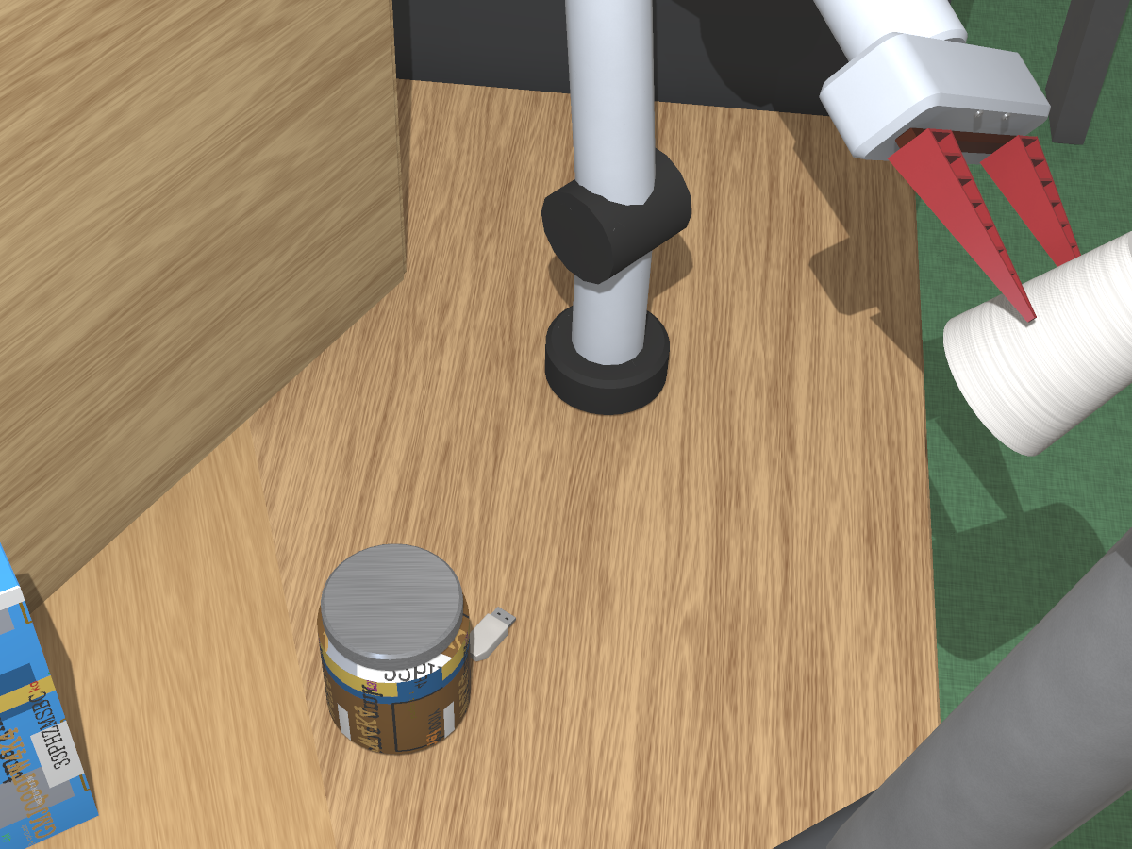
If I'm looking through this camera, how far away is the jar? 966 millimetres.
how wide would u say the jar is 83 millimetres.
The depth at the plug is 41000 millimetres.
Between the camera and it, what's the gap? It looks closer to 1085 millimetres, so I'd double-check that 41000 millimetres.
